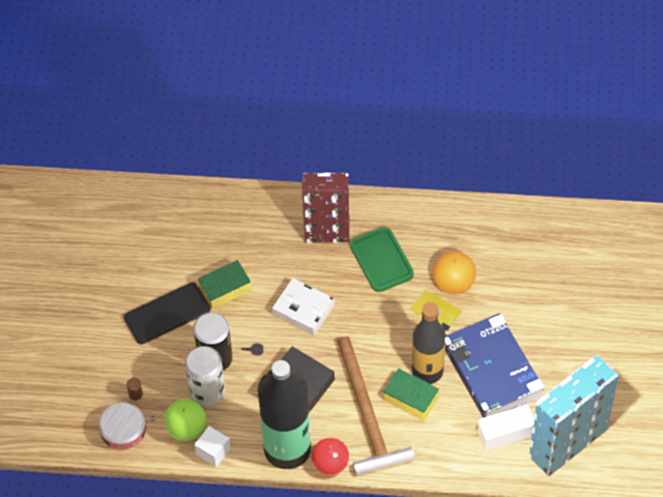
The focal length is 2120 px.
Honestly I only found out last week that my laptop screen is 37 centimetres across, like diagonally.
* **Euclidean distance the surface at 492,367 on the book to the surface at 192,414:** 56 centimetres
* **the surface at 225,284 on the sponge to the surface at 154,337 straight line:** 17 centimetres
